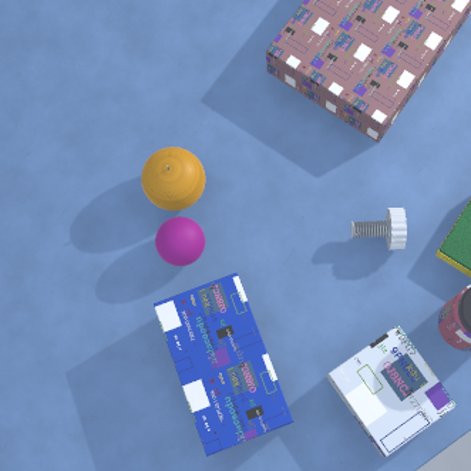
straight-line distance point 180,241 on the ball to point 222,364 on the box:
5.7 inches
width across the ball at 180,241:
2.1 inches
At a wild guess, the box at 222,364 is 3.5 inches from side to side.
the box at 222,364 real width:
3.7 inches
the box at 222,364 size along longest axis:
6.6 inches
